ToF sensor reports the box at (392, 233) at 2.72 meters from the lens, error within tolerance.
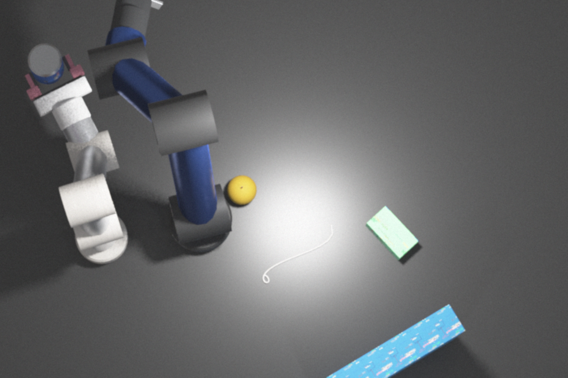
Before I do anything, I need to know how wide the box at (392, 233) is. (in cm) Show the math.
Depth = 272.0 cm (from the question)
Endpoints: (381, 242), (401, 223)
Span in the image = √((401 − 381)² + (242 − 223)²) = 28 px
Focal length ≈ 1880 px
Actual span = depth × span in the image ÷ focal length = 272.0 × 28 ÷ 1880 = 4.1 cm
